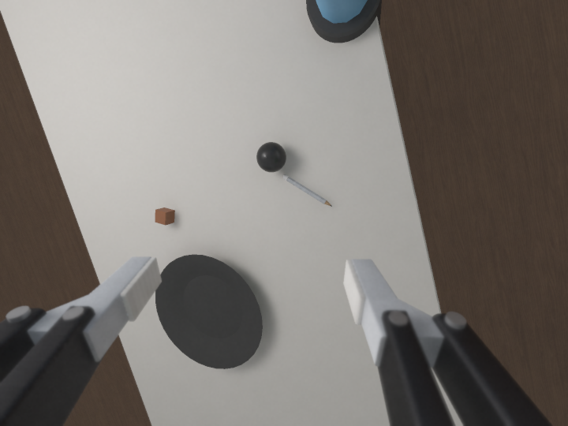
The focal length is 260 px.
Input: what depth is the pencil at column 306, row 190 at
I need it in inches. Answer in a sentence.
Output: Seen from the camera, the pencil at column 306, row 190 lies at a depth of 15 in.
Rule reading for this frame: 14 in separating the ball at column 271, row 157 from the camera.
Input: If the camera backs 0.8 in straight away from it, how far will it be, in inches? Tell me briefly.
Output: That would be 14.8 in.
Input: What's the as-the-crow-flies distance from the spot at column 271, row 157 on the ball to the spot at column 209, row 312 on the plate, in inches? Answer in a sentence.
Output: The straight-line distance between the spot at column 271, row 157 on the ball and the spot at column 209, row 312 on the plate is 12.6 in.
